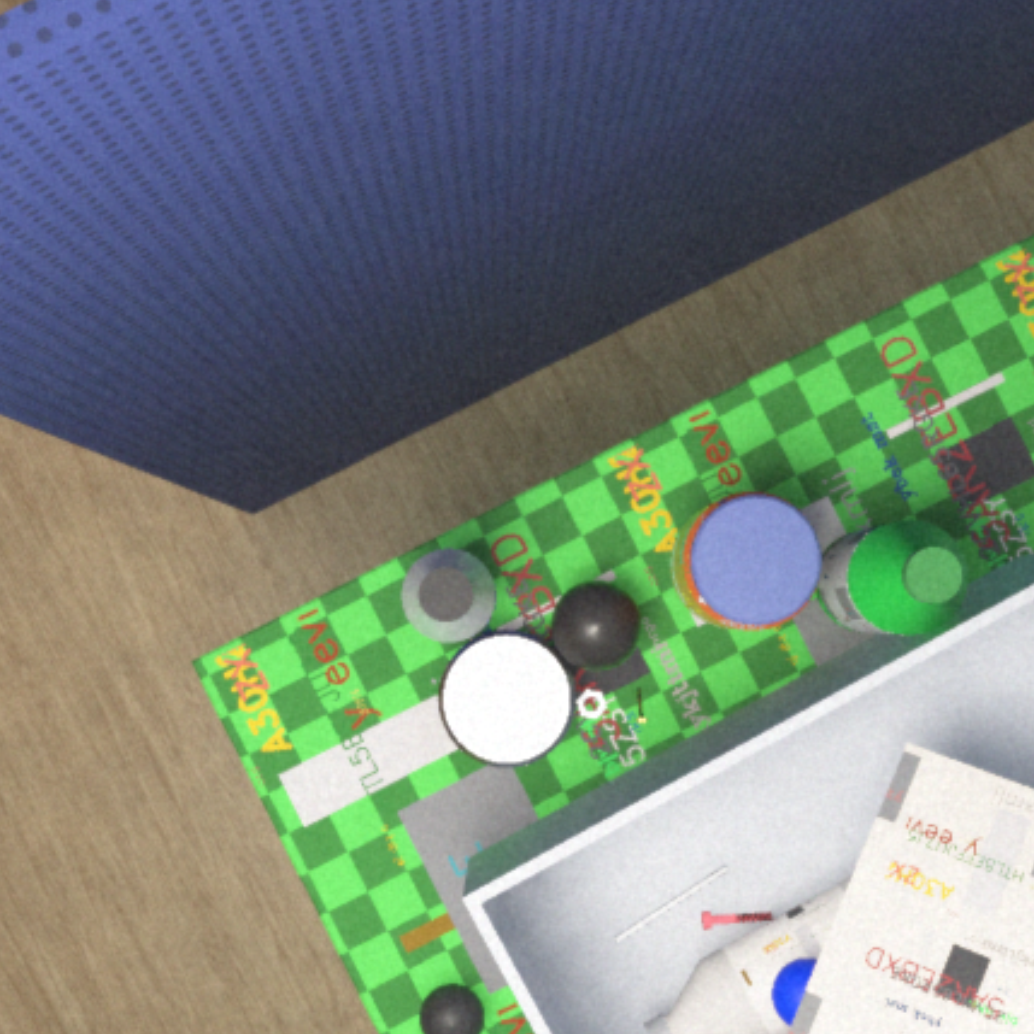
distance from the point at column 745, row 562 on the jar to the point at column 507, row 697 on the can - 17.7 centimetres
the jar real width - 9 centimetres
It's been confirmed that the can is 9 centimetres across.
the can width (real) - 9 centimetres
